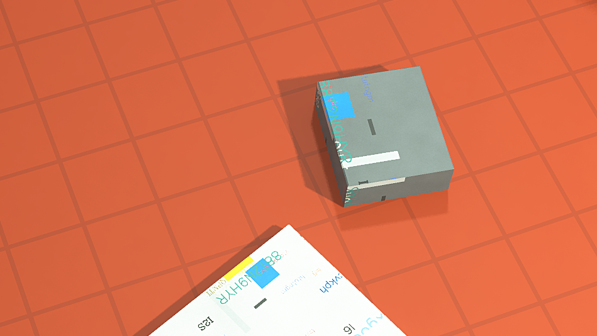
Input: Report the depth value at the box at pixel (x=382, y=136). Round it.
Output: Estimated at 0.98 meters.
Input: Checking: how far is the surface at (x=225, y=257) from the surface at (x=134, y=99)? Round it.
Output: Just about 0.14 meters.
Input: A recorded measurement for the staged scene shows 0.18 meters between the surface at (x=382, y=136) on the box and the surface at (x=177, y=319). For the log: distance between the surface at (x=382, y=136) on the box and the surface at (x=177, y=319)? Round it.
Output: 0.18 meters
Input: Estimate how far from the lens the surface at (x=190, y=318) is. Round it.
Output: 0.9 meters from the camera.
